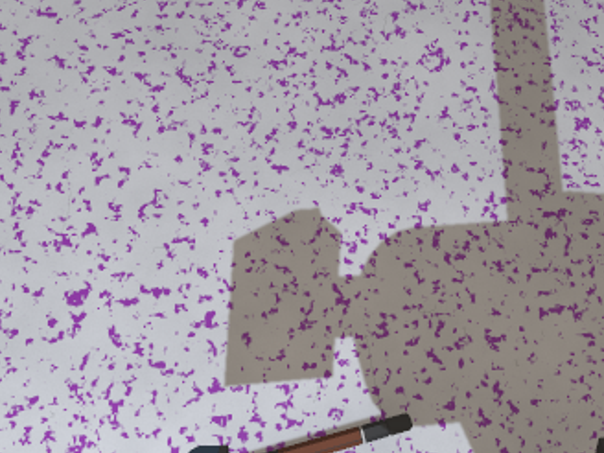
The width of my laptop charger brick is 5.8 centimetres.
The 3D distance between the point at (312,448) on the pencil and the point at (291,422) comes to 1.5 centimetres.
